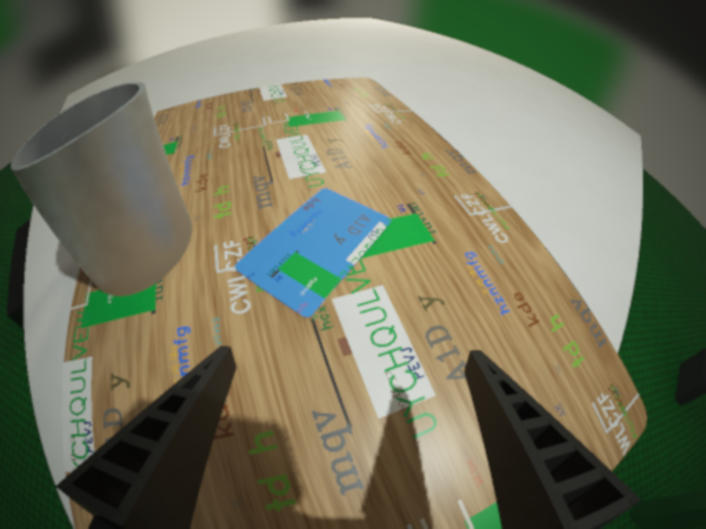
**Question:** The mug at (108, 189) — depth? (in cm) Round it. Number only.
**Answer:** 10

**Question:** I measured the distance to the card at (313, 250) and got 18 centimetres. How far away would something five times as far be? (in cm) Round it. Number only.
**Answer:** 90

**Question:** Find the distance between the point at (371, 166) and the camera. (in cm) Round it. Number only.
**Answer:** 24

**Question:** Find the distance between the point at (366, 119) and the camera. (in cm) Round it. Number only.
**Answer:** 30

